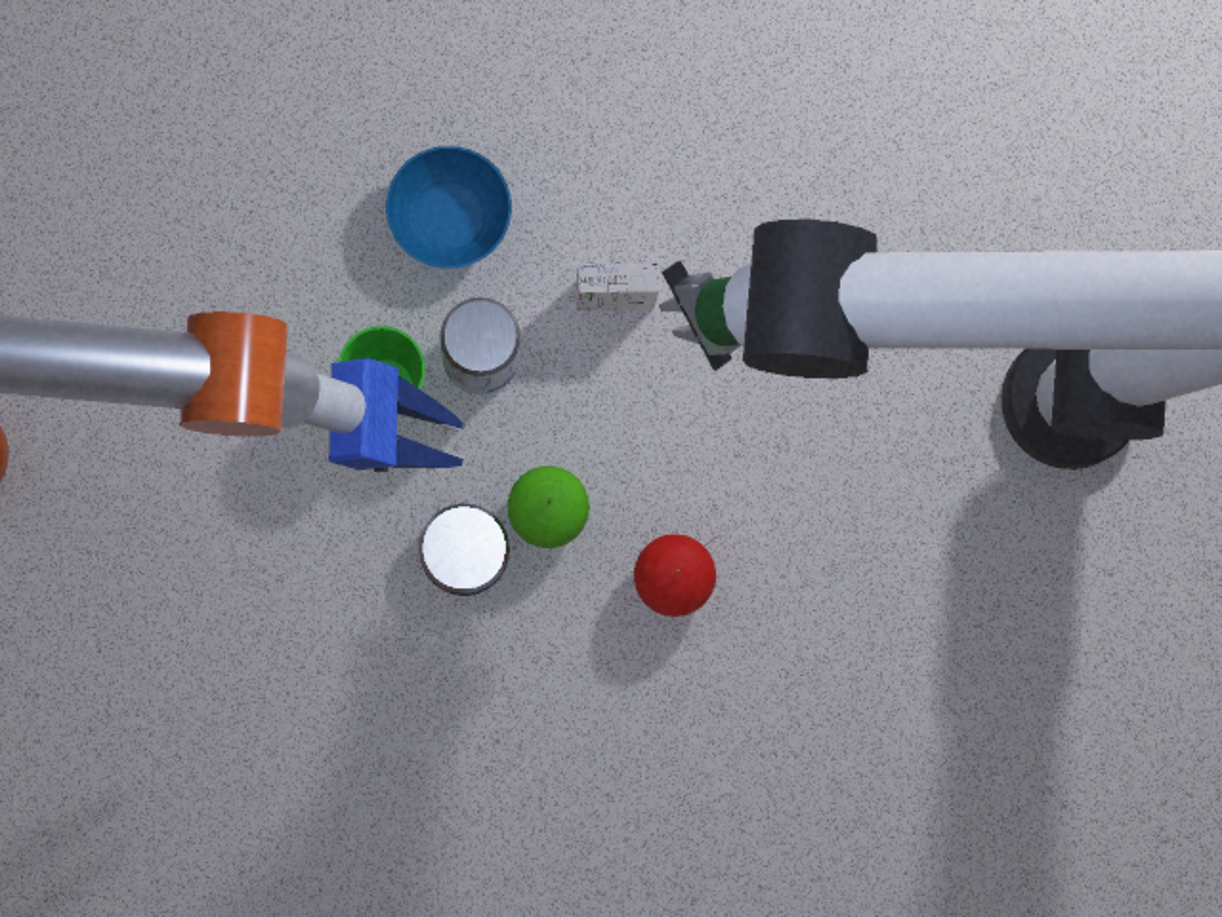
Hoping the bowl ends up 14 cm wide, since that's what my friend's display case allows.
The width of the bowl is 12 cm.
